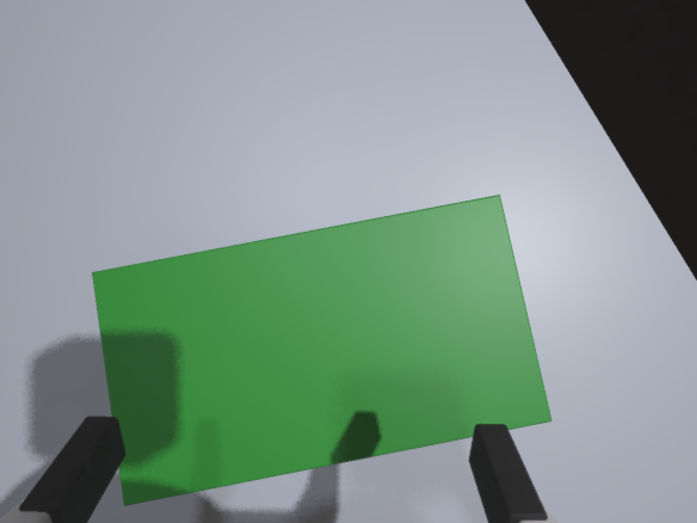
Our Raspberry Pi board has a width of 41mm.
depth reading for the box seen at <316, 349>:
181mm.
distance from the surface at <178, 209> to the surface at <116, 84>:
69mm.
